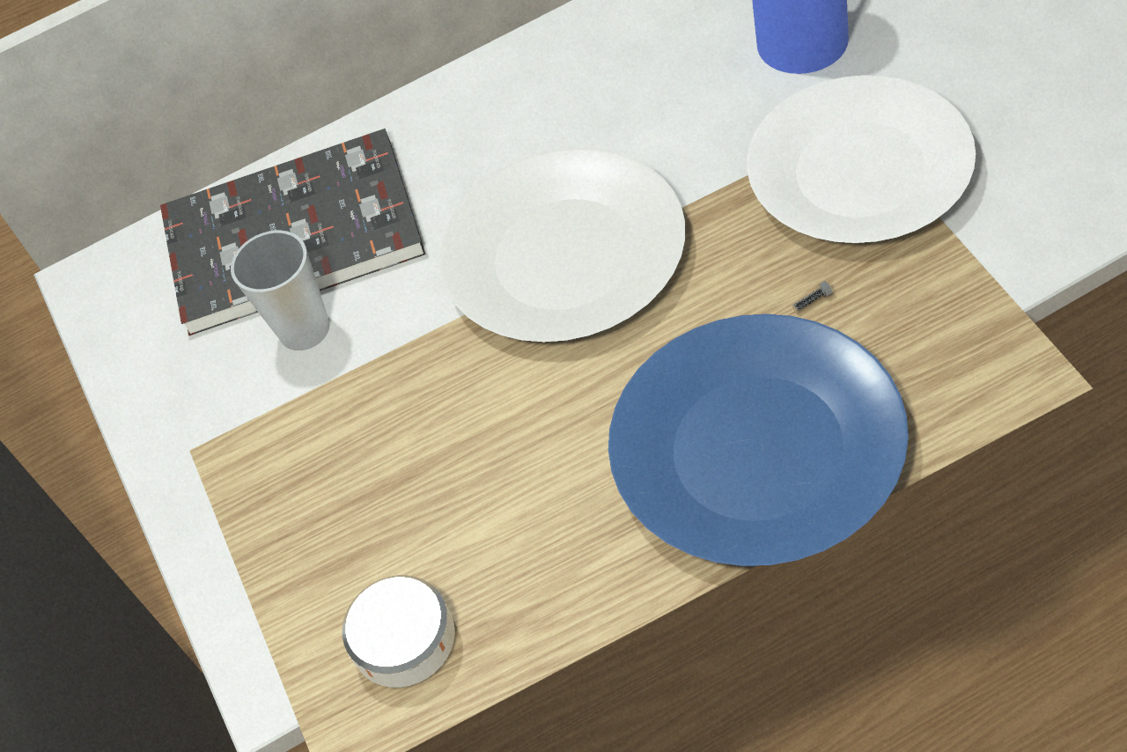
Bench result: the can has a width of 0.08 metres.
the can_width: 0.08 metres.
